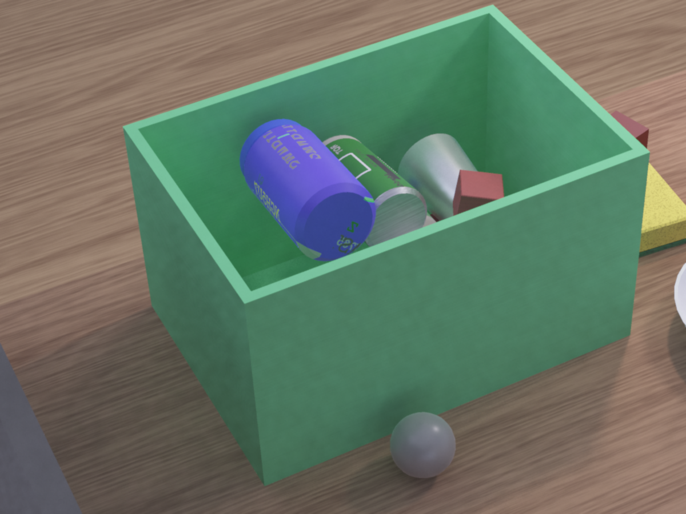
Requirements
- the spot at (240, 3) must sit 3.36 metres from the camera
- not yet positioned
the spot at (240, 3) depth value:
3.39 metres
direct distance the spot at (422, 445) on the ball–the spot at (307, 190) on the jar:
0.24 metres
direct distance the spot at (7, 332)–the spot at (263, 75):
1.66 metres
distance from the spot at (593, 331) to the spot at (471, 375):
0.13 metres
